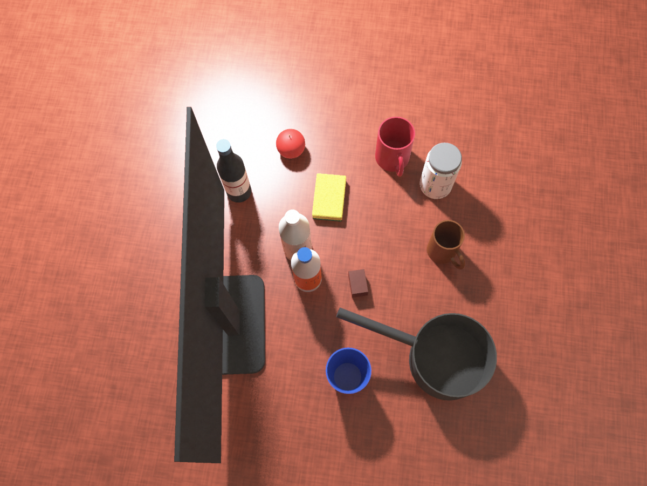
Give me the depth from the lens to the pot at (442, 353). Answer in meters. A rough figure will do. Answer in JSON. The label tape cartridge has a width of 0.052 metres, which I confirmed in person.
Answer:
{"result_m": 1.4}
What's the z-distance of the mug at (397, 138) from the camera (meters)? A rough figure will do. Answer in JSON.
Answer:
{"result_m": 1.6}
